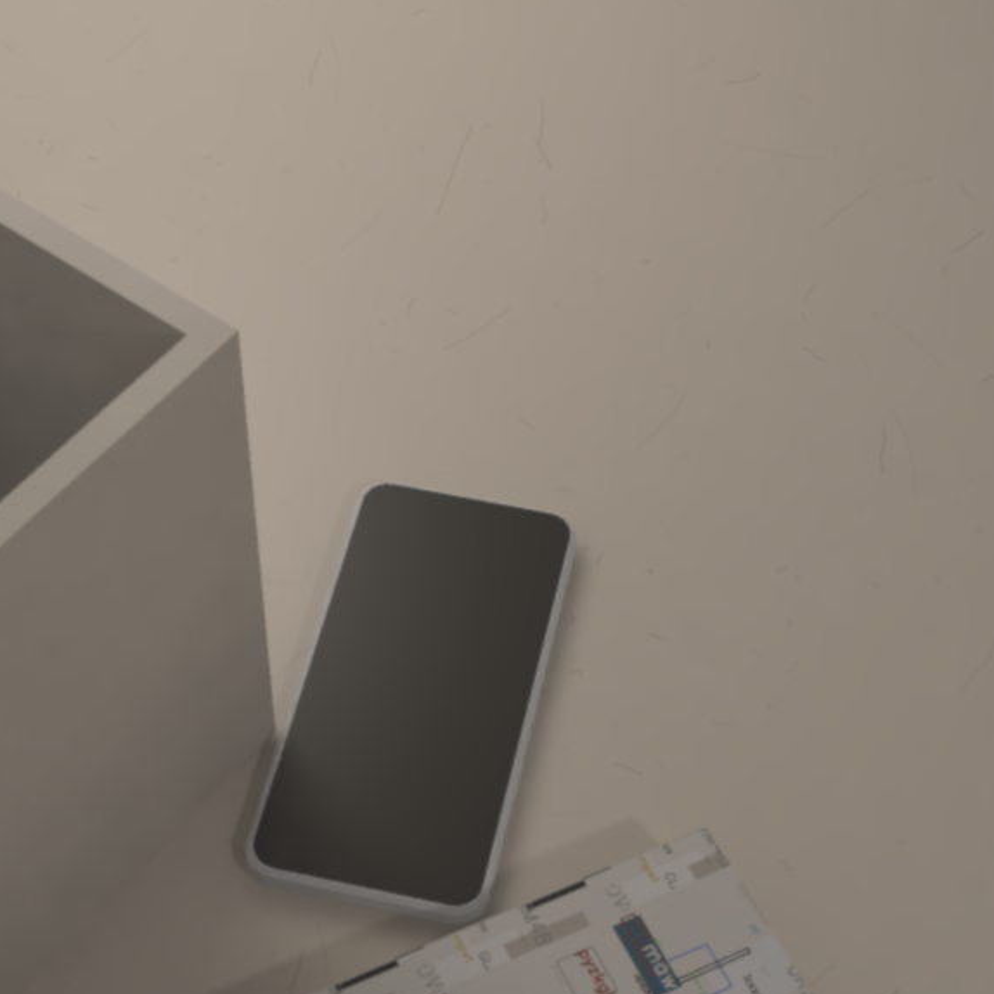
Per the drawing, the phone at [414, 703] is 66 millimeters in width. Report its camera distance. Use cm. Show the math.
Real span ≈ 6.6 cm, as given
Edge pixels: (301, 671), (530, 727)
Span in pixels = √((530 − 301)² + (727 − 671)²) = 236 px
Focal length ≈ 2270 px
Distance from the camera = focal length × real span / span in pixels = 2270 × 6.6 / 236 = 63.5 cm
